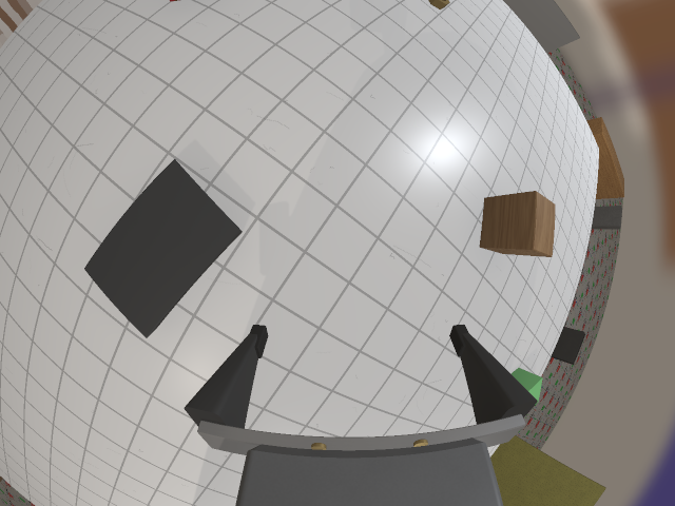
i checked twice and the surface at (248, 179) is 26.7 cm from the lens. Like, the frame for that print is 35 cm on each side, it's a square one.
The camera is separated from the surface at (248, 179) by 26.7 cm.
